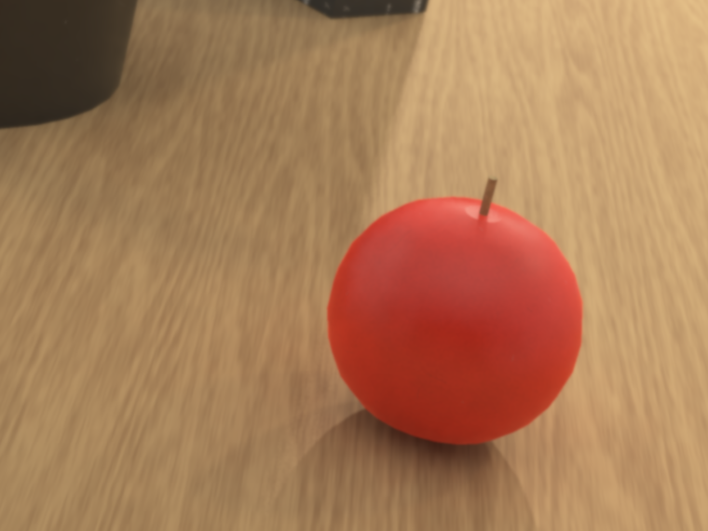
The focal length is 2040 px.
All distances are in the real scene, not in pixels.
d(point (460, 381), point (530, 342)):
2 cm
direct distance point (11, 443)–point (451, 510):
10.9 cm
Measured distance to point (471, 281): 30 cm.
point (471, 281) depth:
30 cm
